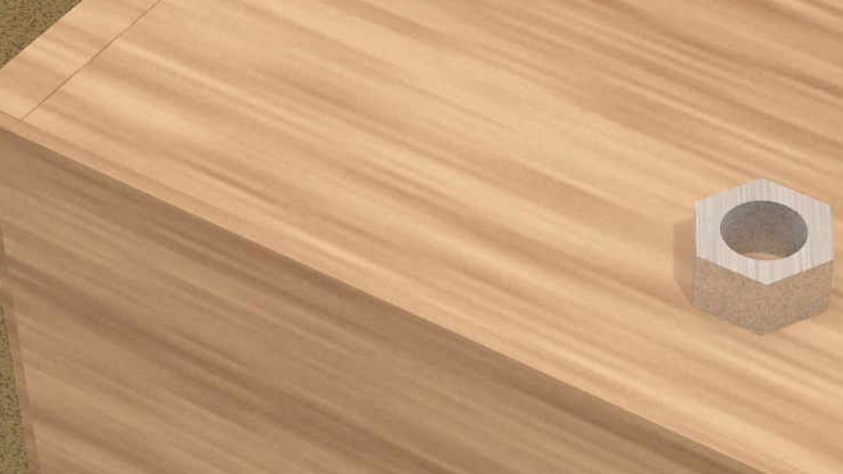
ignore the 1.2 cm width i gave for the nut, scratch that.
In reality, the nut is 2.6 cm wide.
